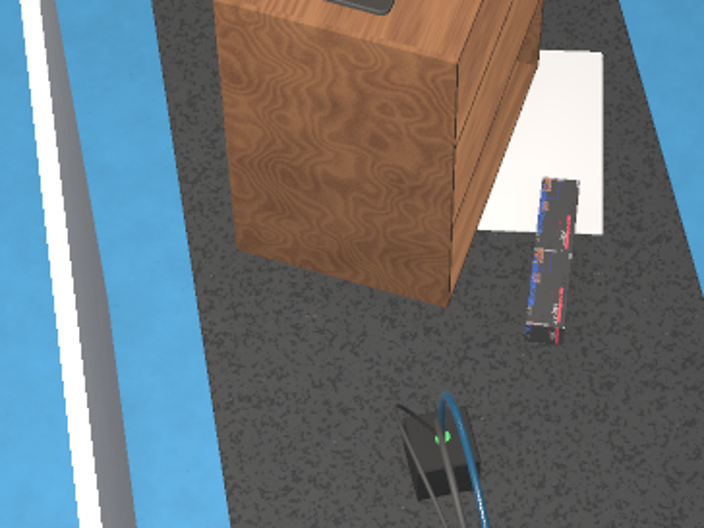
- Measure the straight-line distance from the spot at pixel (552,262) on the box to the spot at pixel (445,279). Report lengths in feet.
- ~0.4 feet
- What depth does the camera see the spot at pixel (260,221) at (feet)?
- 9.6 feet.
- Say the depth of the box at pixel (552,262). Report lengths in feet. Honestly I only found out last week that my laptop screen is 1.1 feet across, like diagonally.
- Maybe 9.6 feet.
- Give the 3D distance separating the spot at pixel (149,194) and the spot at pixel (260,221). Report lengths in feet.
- Straight line: 4 feet.
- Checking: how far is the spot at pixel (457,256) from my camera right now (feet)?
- Approximately 9.7 feet.
